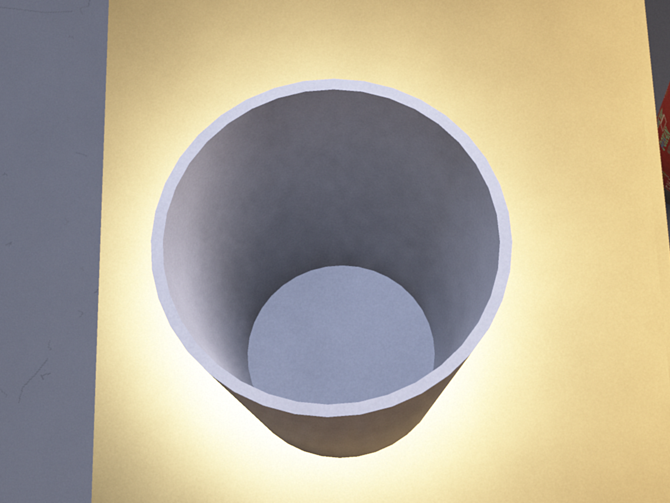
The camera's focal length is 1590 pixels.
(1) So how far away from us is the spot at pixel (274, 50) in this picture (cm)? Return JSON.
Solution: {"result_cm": 51.6}
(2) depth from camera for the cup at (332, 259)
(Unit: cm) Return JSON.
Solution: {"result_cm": 48.1}
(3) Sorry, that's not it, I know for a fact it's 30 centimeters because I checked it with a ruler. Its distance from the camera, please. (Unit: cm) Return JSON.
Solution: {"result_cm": 30}
